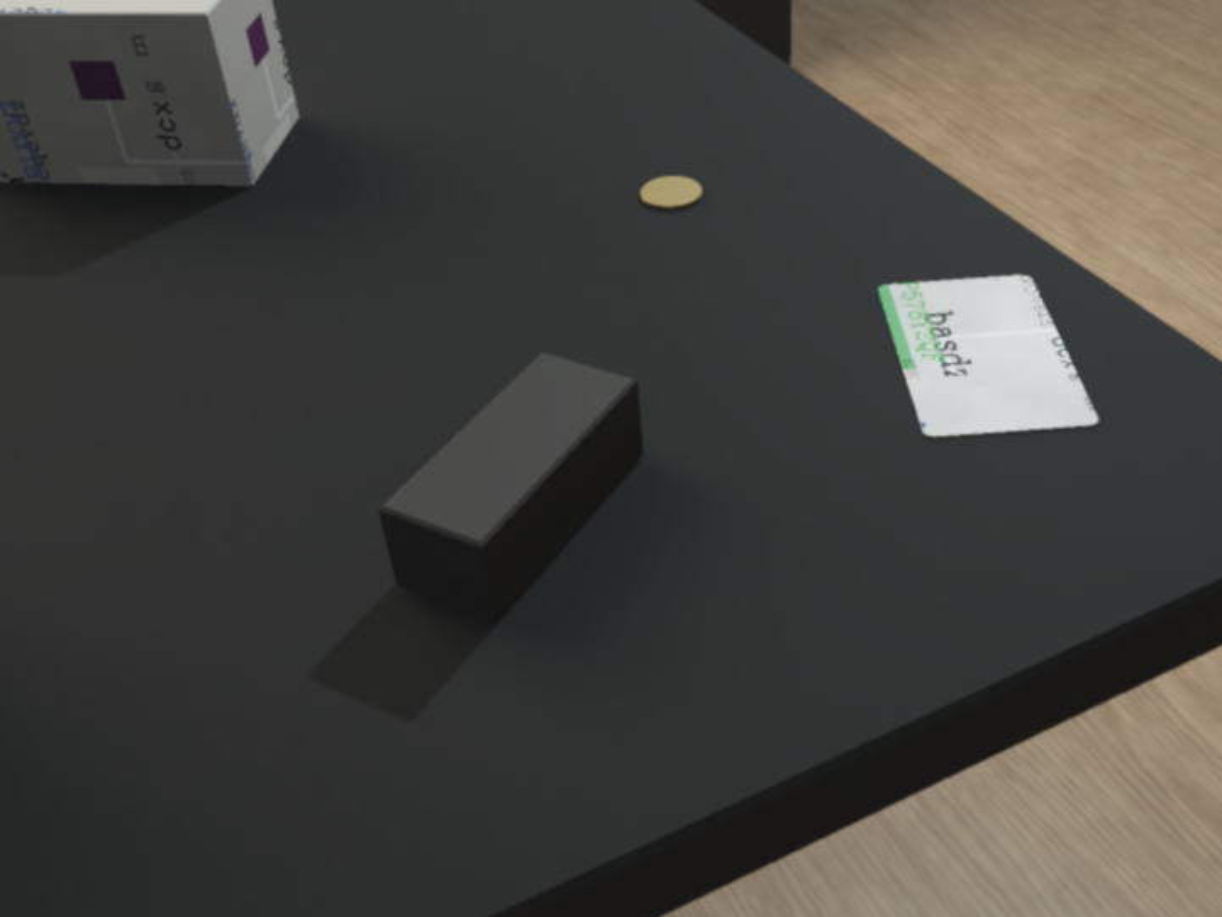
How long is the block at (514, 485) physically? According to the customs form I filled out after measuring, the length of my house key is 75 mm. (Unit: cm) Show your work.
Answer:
Depth ≈ 39.8 cm
Edges: (415, 590), (608, 372)
Size in the image = √((608 - 415)² + (590 - 372)²) = 291 px
Focal length ≈ 1410 px
Physical size = depth × size in the image / focal length = 39.8 × 291 / 1410 = 8.2 cm
